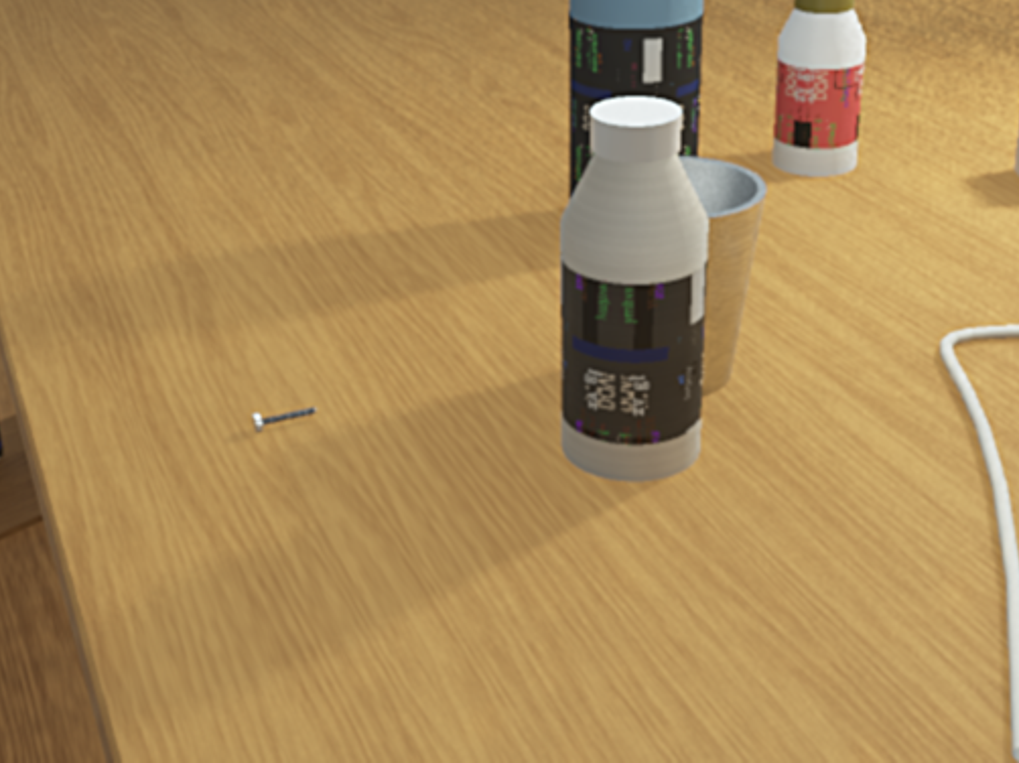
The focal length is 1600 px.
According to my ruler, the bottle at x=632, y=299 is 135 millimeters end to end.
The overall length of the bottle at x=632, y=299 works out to 135 millimeters.
